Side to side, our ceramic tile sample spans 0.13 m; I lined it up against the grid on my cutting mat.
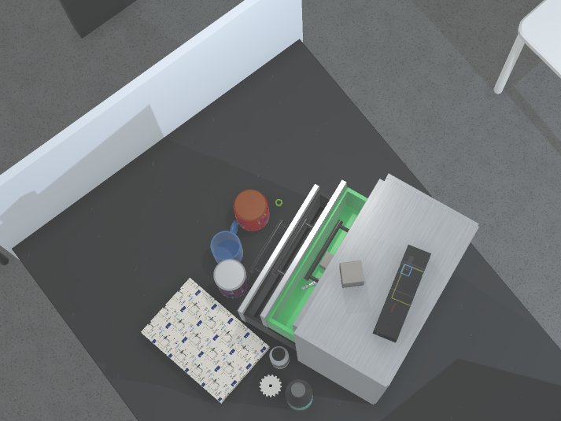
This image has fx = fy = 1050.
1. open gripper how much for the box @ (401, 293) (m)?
0.05
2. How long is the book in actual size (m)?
0.25
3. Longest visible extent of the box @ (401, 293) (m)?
0.18
